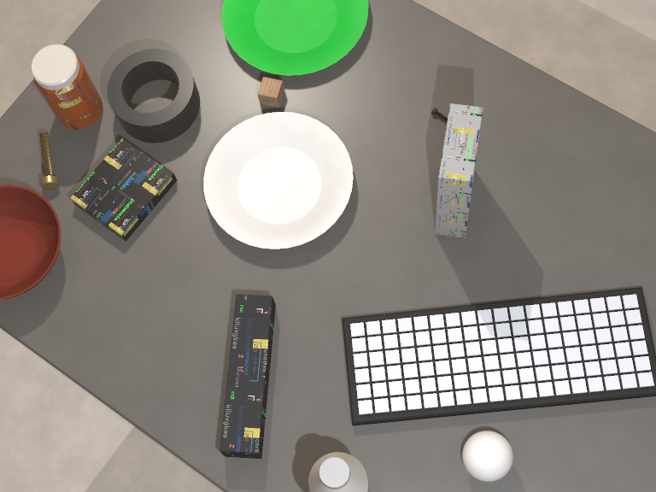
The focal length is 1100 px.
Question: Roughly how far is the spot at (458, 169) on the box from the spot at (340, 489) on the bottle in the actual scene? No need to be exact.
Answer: 37 centimeters.

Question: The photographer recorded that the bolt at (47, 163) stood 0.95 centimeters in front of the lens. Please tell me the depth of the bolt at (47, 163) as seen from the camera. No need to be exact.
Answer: 0.95 centimeters can't be right. It looks like about 143 centimeters.

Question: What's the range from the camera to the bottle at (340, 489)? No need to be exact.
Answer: 111 centimeters.

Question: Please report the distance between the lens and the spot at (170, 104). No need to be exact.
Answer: 141 centimeters.

